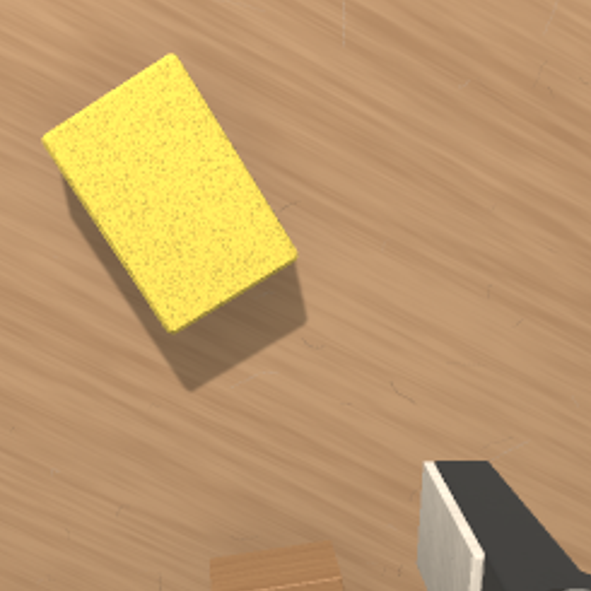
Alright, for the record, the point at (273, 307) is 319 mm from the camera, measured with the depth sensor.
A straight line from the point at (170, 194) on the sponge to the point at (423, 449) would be 130 mm long.
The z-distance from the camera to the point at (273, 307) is 319 mm.
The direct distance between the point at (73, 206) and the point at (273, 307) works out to 75 mm.
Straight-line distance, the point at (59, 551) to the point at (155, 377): 74 mm.
